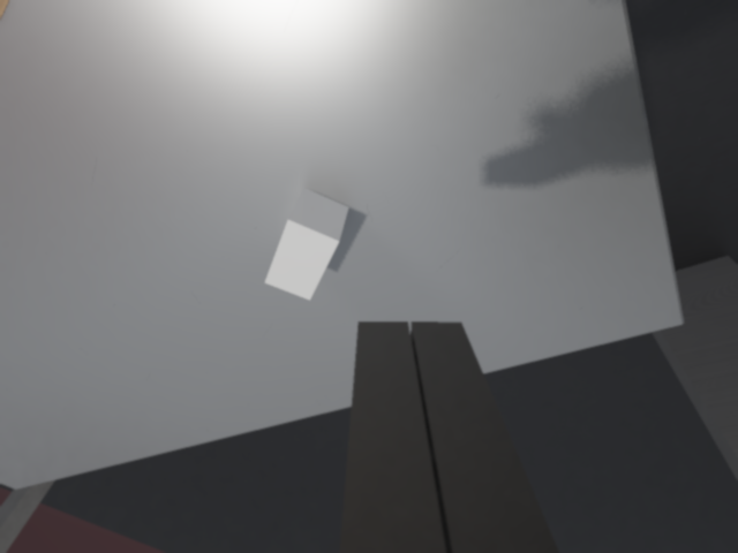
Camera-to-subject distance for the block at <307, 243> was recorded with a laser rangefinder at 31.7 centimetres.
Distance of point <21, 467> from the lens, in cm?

89.2

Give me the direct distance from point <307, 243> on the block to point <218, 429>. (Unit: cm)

49.5

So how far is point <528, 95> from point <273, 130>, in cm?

19.3

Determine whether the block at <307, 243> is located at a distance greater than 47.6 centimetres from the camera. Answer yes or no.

no

